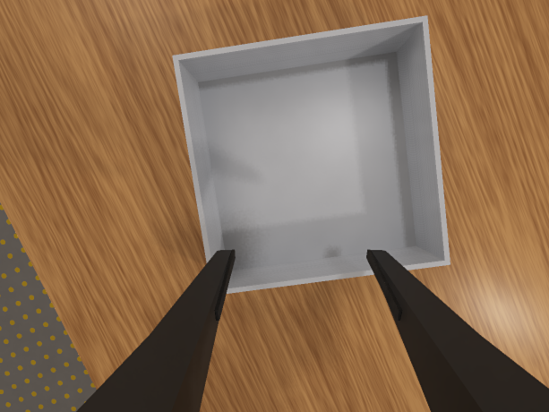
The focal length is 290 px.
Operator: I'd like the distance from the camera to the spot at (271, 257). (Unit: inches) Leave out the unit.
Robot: 8
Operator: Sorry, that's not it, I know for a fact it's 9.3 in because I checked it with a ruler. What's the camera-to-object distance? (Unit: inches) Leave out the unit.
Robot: 9.3
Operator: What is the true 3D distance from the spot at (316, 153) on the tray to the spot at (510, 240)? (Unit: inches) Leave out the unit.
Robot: 6.7
